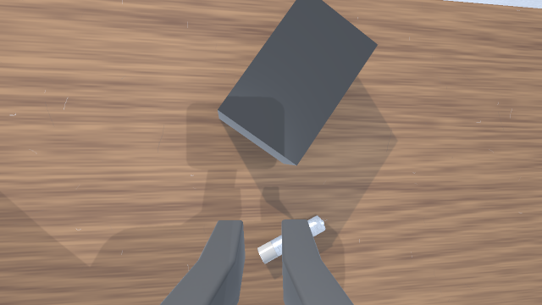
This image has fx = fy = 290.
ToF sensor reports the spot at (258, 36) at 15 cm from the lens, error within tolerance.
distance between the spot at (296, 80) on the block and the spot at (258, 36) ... 4 cm
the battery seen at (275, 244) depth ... 14 cm
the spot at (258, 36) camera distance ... 15 cm
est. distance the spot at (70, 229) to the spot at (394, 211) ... 16 cm
